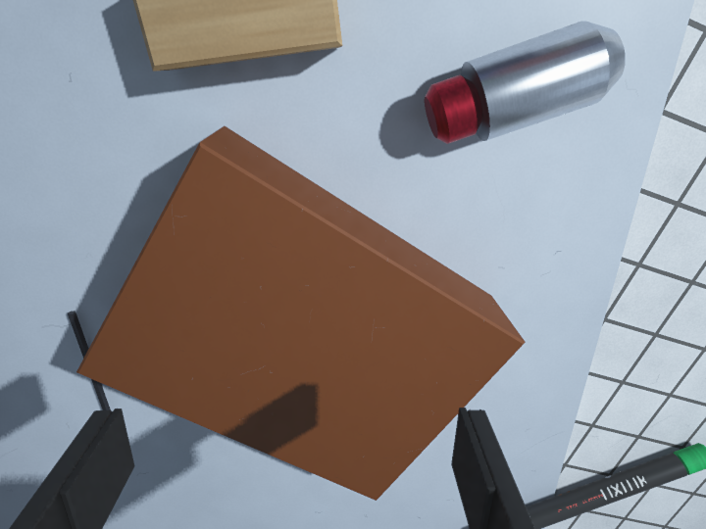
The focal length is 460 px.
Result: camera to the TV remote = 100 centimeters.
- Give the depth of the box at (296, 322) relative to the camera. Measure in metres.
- 0.141 m.
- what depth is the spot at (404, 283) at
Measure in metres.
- 0.138 m.
